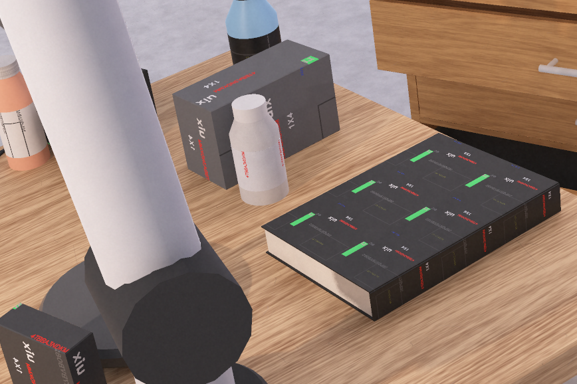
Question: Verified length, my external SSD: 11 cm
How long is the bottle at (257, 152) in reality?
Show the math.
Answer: Depth ≈ 105.1 cm
Edge pixels: (247, 94), (266, 204)
Size in pixels = √((266 − 247)² + (204 − 94)²) = 112 px
Focal length ≈ 1190 px
True size = depth × size in pixels ÷ focal length = 105.1 × 112 ÷ 1190 = 9.9 cm
